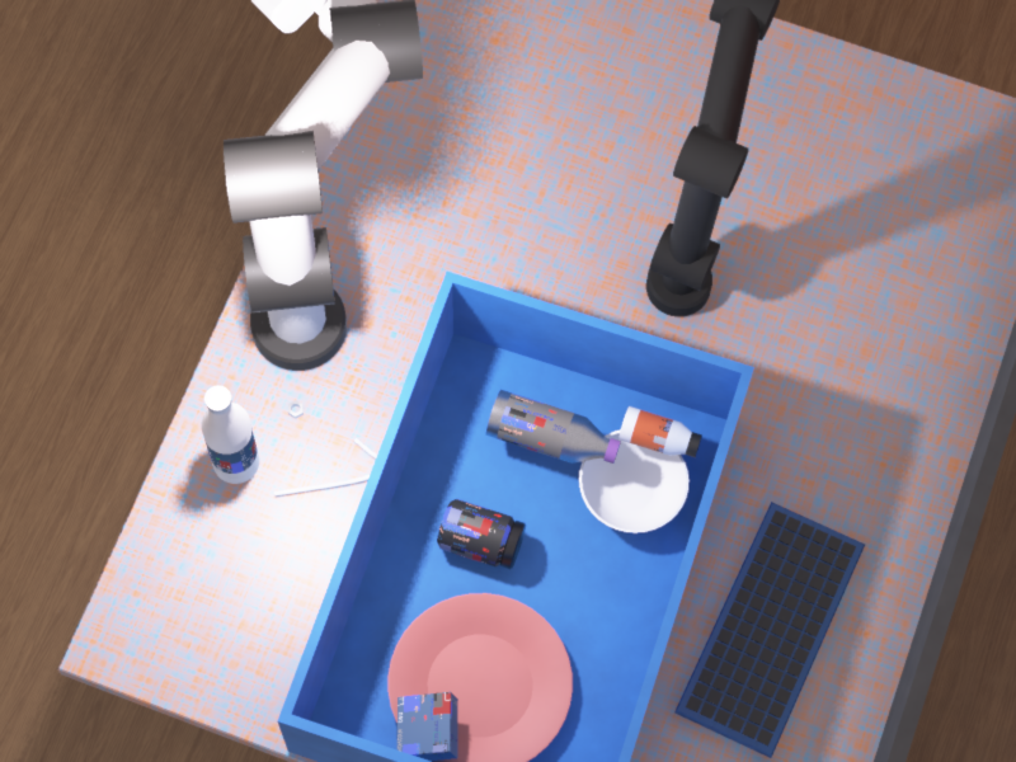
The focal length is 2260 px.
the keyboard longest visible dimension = 0.3 m
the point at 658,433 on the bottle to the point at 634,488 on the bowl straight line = 0.1 m
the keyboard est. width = 0.13 m
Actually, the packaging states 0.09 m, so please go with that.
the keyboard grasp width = 0.09 m
